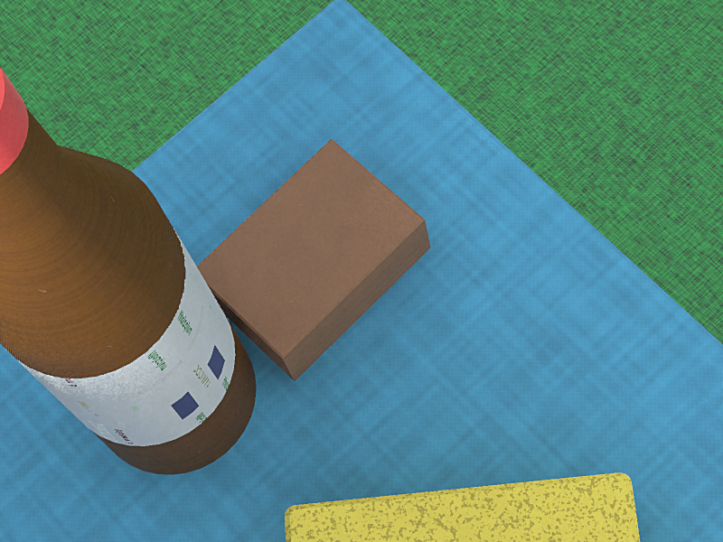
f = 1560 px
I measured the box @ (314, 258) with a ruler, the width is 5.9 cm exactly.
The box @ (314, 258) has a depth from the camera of 44.5 cm.
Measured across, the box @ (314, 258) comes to 5.9 cm.
